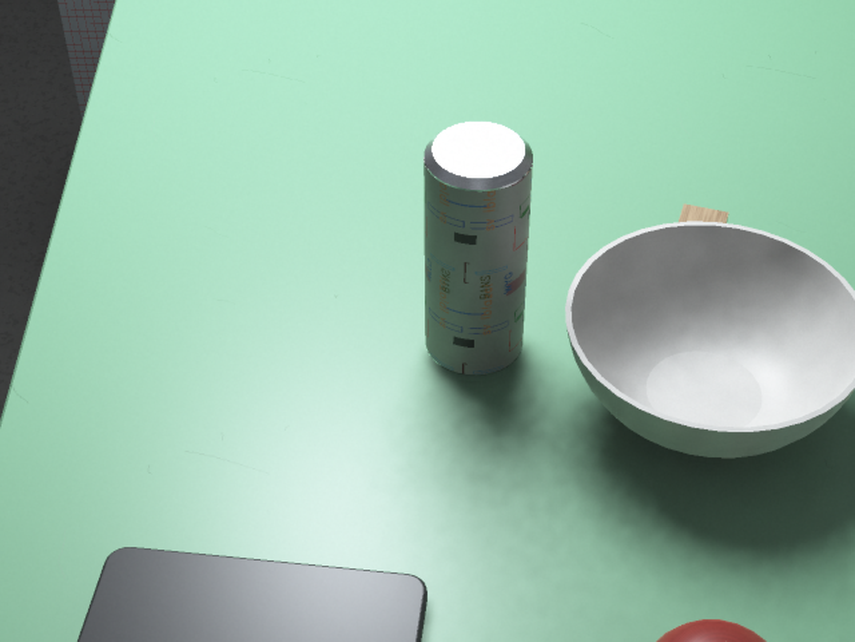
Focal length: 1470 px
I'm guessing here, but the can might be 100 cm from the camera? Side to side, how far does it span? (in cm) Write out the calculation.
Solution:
Distance ~ 73.6 cm
Edge pixels: (425, 248), (527, 248)
Apparent size = 527 - 425 = 102 px
Real size = distance * apparent size / focal length = 73.6 * 102 / 1470 = 5.1 cm
